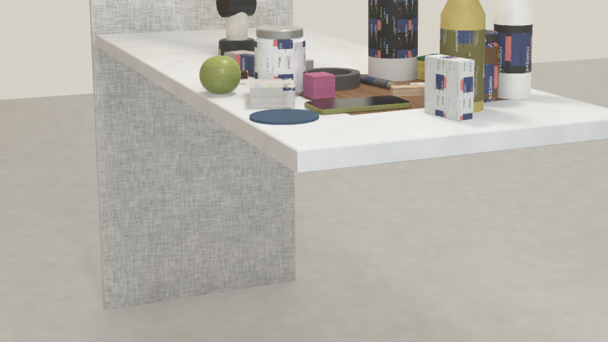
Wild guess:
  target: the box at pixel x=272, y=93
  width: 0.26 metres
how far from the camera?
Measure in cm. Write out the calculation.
Actual span ≈ 6.6 cm
Edge pixels: (249, 93), (294, 92)
Span in the image = √((294 − 249)² + (93 − 92)²) = 45 px
Focal length ≈ 960 px
Depth = focal length × actual span / span in the image = 960 × 6.6 / 45 = 140.8 cm
